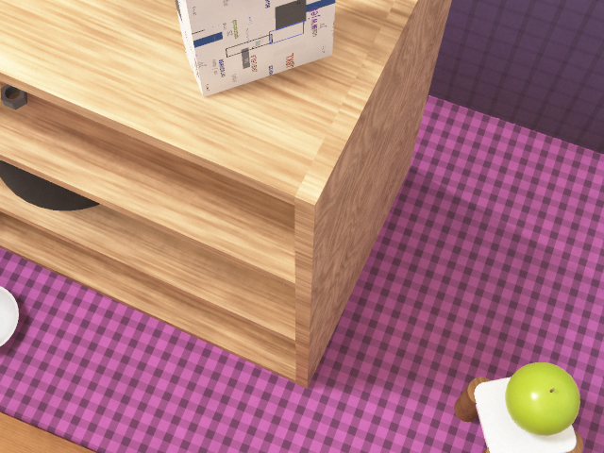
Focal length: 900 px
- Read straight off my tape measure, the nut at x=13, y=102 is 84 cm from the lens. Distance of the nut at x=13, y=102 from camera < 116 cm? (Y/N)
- Y.
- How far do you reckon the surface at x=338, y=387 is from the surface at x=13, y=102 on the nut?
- Roughly 53 cm.
